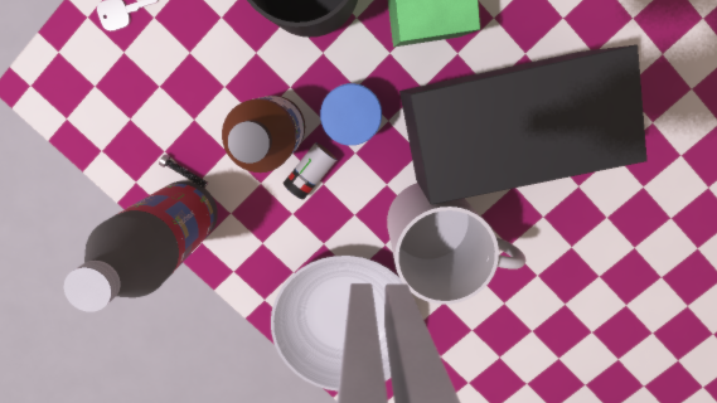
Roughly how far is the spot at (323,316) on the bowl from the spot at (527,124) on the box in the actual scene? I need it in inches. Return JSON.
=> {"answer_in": 11}
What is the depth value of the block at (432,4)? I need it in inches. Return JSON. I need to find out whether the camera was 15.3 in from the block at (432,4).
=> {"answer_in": 14.9}
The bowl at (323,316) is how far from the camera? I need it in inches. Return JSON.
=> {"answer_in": 20.4}
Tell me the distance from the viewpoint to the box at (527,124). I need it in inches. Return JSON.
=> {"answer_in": 14.9}
